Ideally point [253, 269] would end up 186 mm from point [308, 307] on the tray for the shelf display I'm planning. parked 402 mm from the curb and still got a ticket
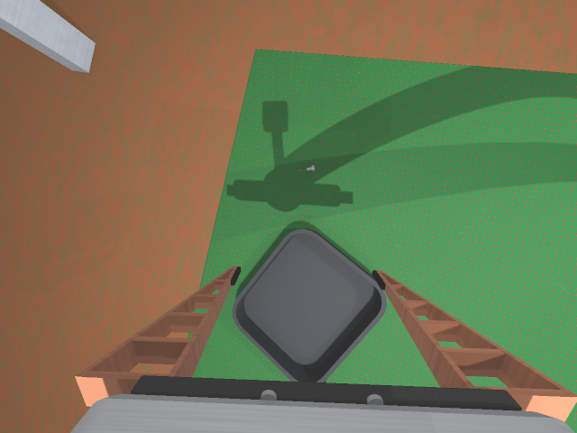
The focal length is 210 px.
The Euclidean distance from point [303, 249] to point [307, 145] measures 181 mm.
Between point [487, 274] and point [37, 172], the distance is 2224 mm.
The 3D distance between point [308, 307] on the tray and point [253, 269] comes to 116 mm.
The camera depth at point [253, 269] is 377 mm.
